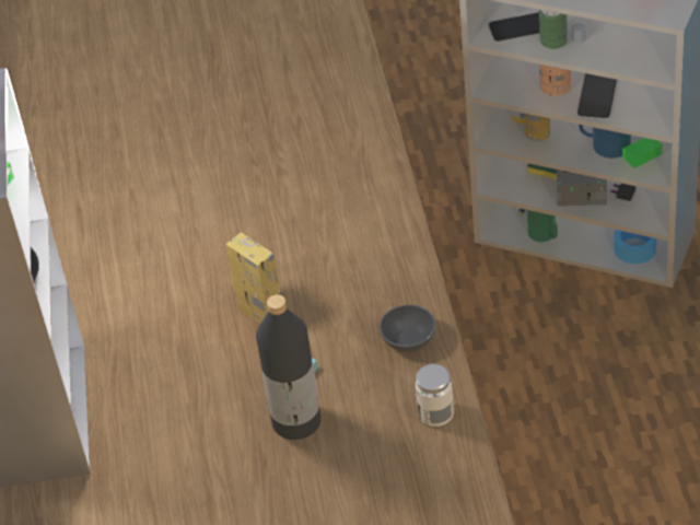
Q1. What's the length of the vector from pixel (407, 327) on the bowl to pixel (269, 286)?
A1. Looks like 0.9 ft.

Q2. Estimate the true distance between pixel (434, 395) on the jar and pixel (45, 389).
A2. Just about 2.2 ft.

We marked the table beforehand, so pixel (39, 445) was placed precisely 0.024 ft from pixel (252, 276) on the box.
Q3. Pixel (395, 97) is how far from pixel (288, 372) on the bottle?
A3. Approximately 7.2 ft.

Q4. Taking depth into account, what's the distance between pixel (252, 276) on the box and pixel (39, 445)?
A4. That 0.024 ft doesn't fit this picture. I'd estimate 1.6 ft.

